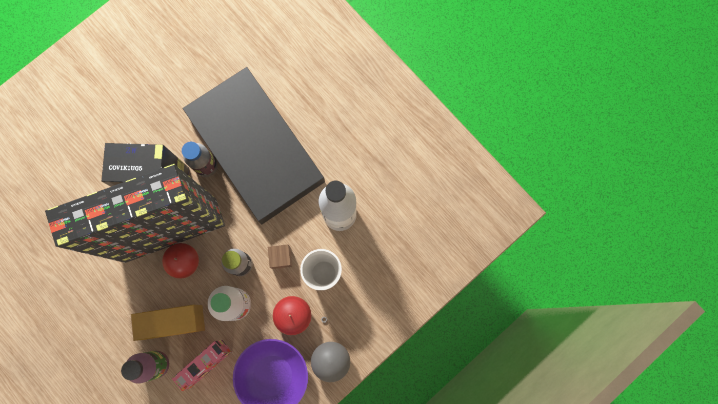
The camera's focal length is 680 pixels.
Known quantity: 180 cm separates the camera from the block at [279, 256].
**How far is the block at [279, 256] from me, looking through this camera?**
180 cm.

